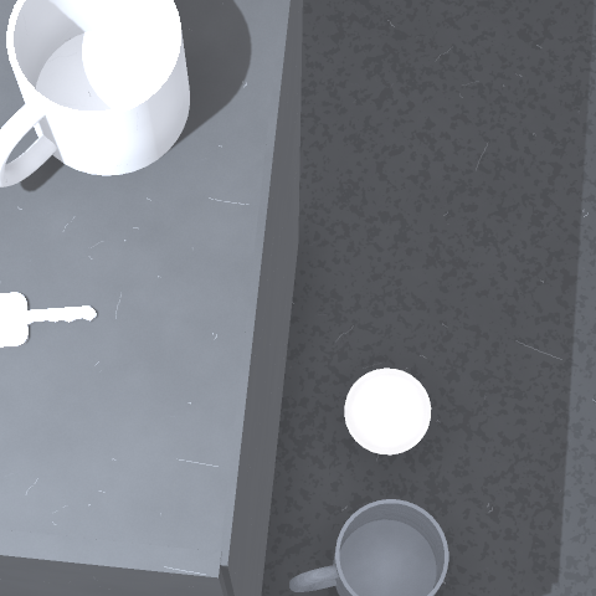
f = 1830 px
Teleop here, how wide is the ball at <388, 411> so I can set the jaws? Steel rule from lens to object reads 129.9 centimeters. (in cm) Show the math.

Depth = 129.9 cm (your figure)
Edges: (345, 411), (430, 411)
Size in the image = 430 - 345 = 85 px
Real size = depth · size in the image / focal length = 129.9 · 85 / 1830 = 6.0 cm
